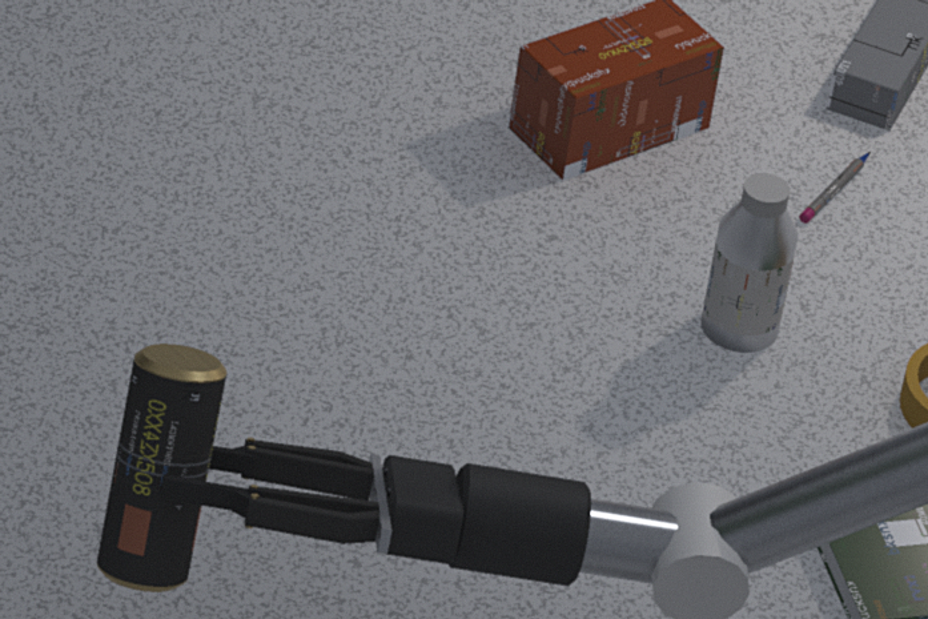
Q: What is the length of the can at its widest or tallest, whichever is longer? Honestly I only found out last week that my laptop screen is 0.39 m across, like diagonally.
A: ~0.14 m
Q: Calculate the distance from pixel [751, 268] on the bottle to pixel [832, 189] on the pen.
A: ~0.2 m
